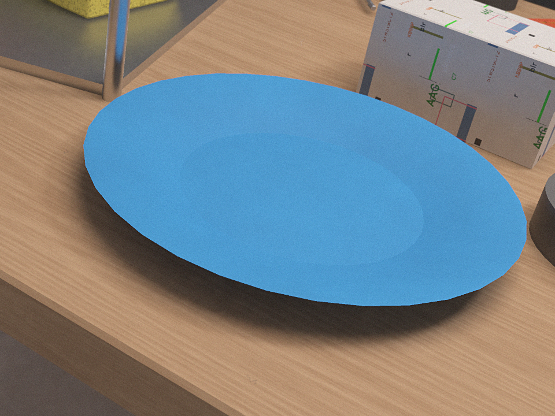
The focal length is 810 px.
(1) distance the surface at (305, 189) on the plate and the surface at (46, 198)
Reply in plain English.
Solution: The distance is about 4.9 inches.
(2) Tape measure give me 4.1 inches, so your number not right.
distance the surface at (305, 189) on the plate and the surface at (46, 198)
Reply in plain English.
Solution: Using the given value, 4.1 inches.
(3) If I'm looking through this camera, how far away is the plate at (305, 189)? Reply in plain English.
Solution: That's 13.2 inches.
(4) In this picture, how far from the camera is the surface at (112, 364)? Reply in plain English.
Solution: 9.7 inches.
